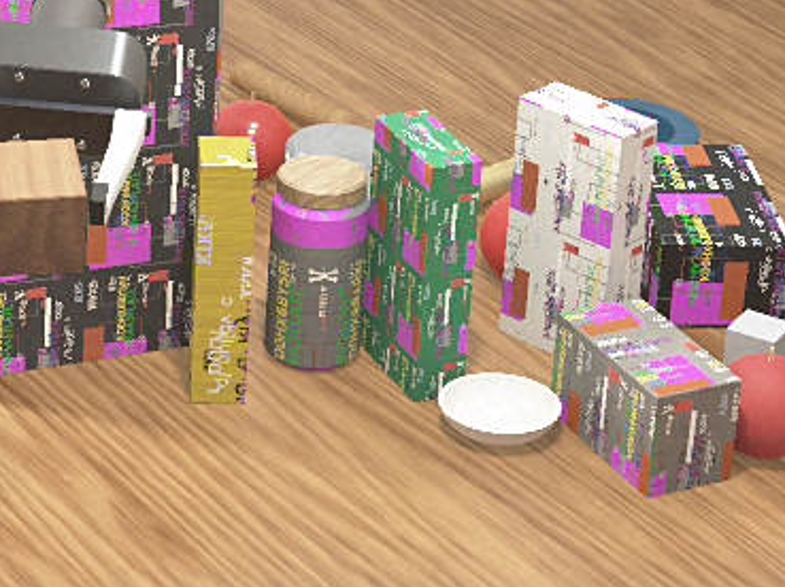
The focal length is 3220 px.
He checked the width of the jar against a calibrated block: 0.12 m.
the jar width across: 0.12 m
